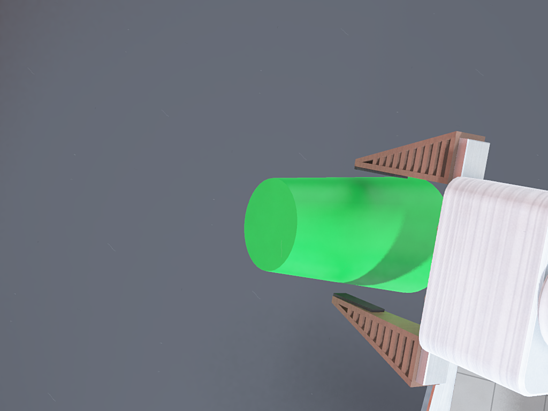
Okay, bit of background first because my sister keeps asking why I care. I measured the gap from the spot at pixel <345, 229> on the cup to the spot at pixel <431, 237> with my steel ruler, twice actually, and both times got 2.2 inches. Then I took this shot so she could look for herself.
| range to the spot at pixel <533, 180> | 54.8 inches |
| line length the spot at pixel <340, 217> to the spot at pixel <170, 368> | 38.6 inches |
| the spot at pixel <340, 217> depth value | 14.6 inches |
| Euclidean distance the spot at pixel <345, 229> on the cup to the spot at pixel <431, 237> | 2.2 inches |
